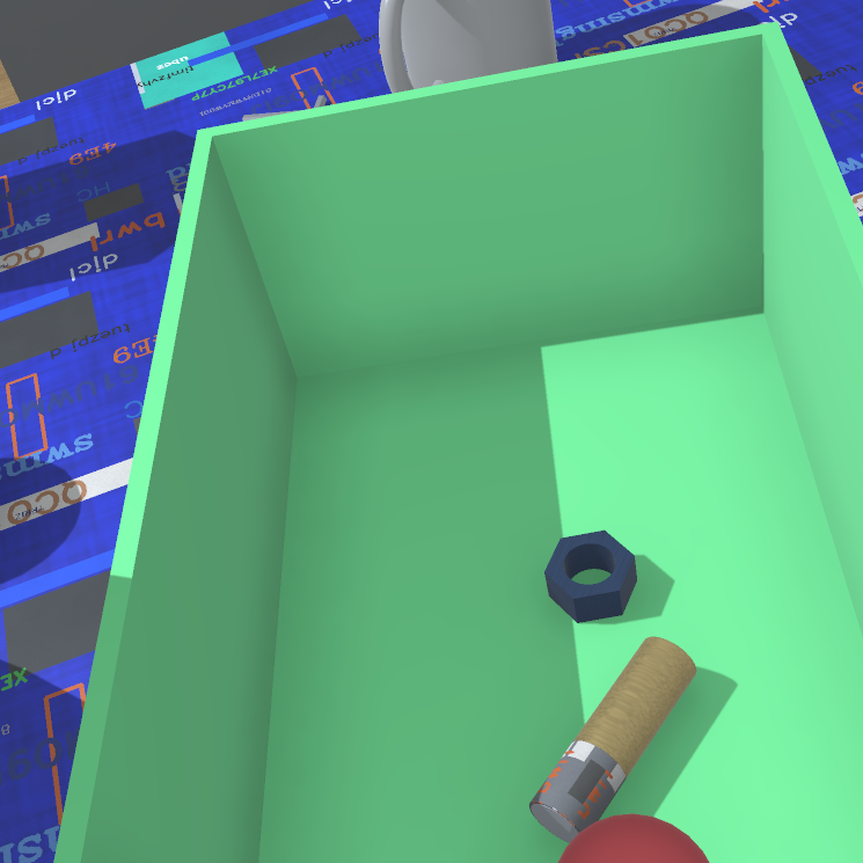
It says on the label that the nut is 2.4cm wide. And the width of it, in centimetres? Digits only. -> 2.4
